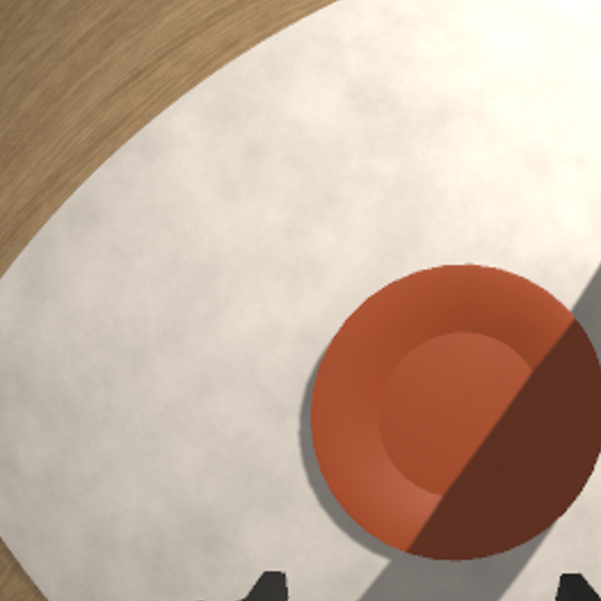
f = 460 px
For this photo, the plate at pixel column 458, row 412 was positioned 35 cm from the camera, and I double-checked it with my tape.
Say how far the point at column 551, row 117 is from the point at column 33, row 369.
Approx. 55 cm

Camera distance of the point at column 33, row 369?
Approx. 43 cm

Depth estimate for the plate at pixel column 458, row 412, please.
35 cm

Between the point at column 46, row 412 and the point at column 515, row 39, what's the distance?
Approx. 58 cm

